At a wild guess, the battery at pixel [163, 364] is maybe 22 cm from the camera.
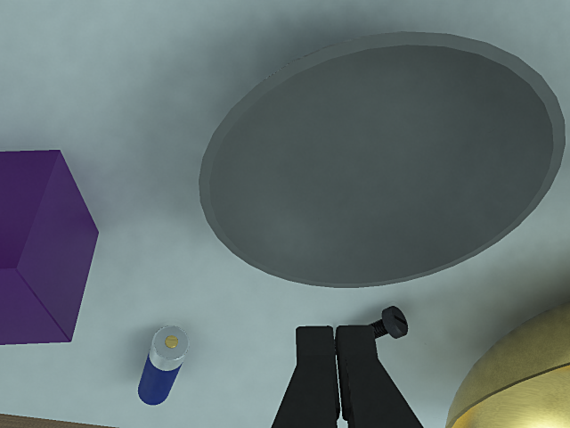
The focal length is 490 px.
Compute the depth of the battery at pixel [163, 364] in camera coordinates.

Roughly 24 cm

